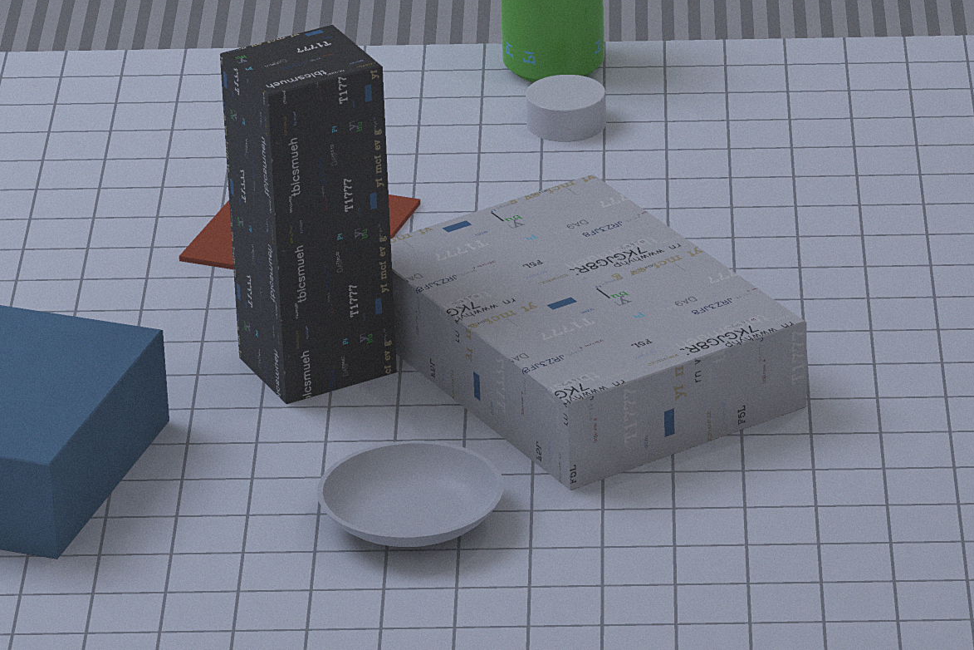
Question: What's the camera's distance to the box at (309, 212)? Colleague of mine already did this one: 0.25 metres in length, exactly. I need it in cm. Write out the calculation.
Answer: Actual span ~ 25.0 cm (your figure)
Endpoints: (299, 33), (322, 393)
Apparent span = sqrt((322 - 299)**2 + (393 - 33)**2) = 361 px
Focal length ~ 4960 px
Depth = focal length * actual span / apparent span = 4960 * 25.0 / 361 = 343.5 cm
